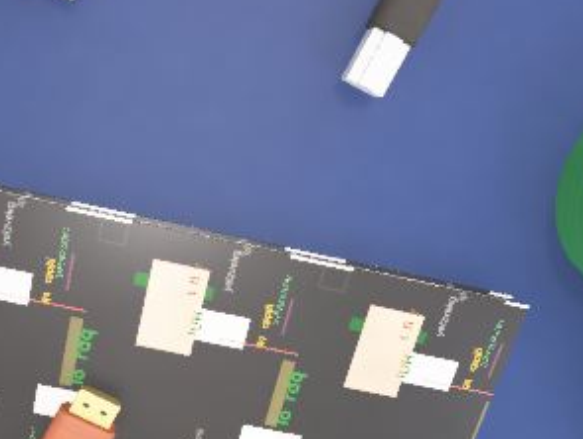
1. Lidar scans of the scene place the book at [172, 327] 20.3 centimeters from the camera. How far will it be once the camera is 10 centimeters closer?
That would be 10.3 centimeters.
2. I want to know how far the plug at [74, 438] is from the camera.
19.4 centimeters.
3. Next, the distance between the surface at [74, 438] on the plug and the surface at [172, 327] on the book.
It comes to 5.2 centimeters.
